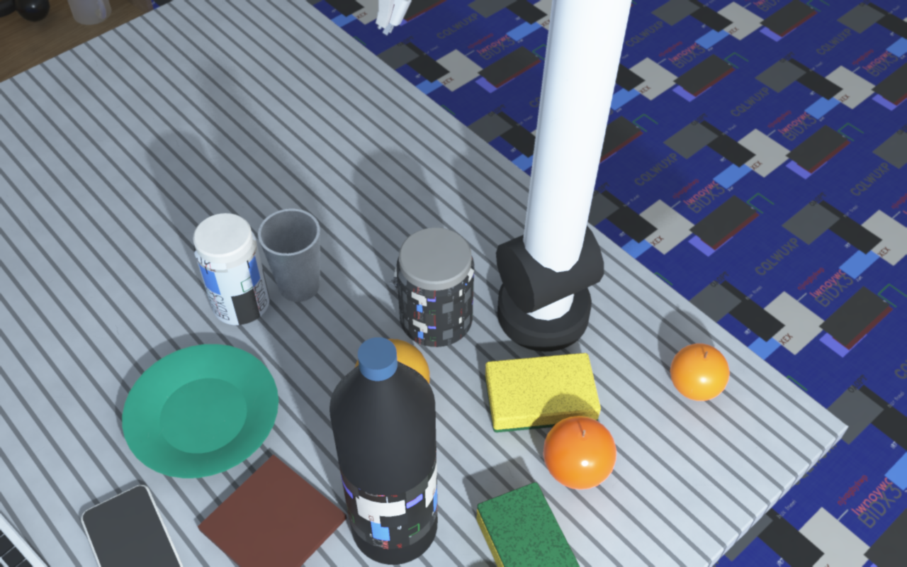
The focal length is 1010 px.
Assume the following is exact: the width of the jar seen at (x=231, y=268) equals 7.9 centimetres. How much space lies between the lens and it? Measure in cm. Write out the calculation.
Physical span = 7.9 cm (given)
Opposite edges: (202, 278), (260, 260)
Span in pixels = √((260 − 202)² + (278 − 260)²) = 61 px
Depth = focal length × physical span ÷ span in pixels = 1010 × 7.9 ÷ 61 = 130.8 cm
